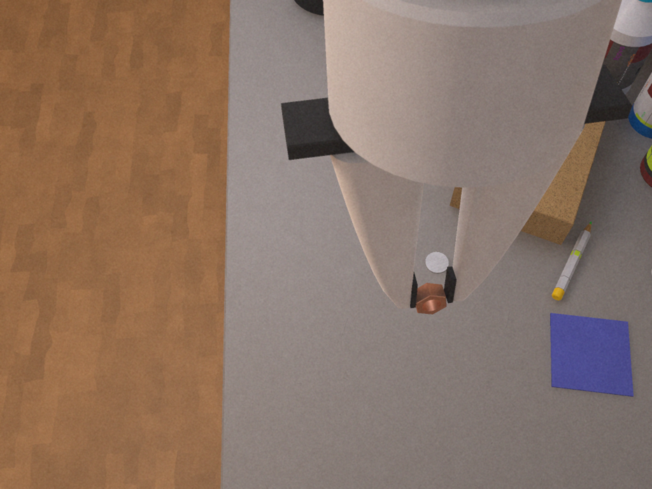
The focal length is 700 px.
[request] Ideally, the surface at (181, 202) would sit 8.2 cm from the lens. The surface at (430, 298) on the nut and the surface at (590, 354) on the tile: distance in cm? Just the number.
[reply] 38.7
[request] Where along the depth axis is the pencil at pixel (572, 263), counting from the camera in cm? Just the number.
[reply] 65.4
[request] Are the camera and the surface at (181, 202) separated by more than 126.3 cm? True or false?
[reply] true
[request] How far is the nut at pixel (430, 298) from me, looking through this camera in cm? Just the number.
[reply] 29.1
